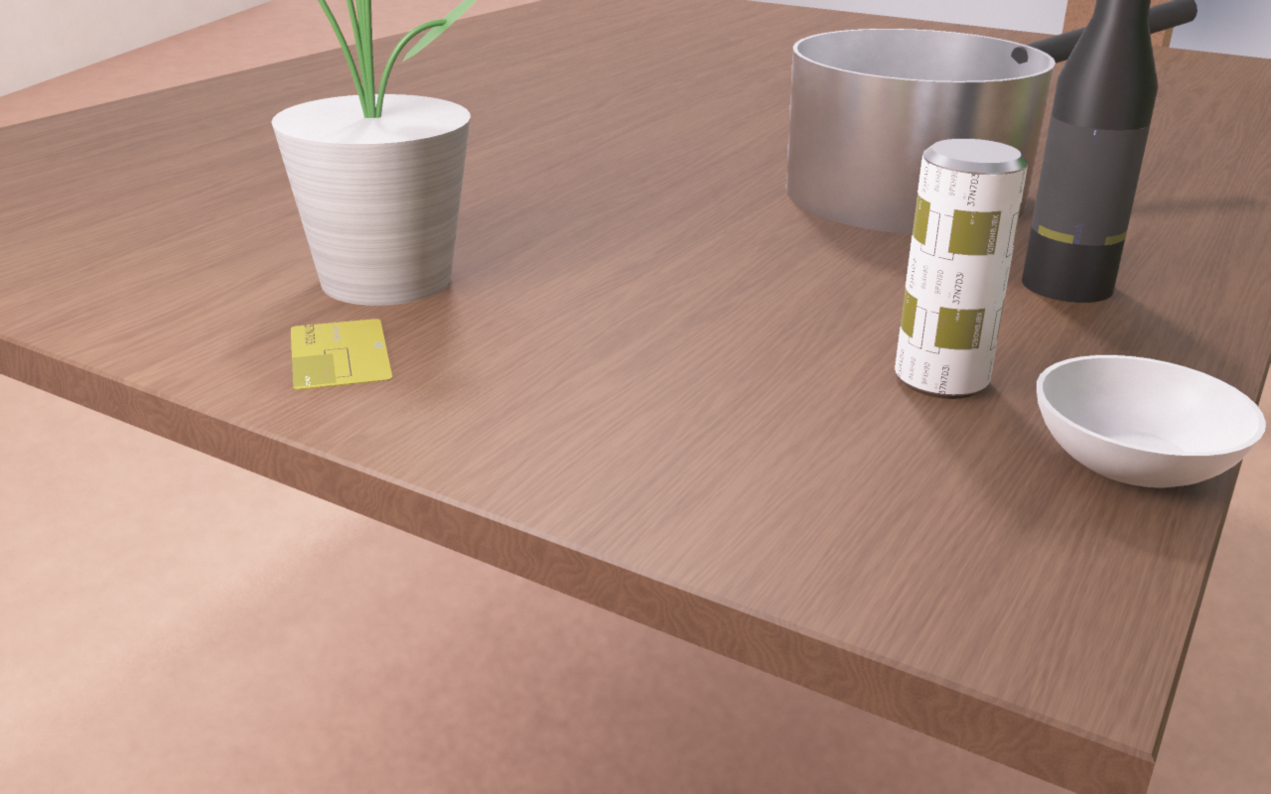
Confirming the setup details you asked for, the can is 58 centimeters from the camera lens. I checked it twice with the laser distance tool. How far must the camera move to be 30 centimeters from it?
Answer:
That comes to 28 centimeters.
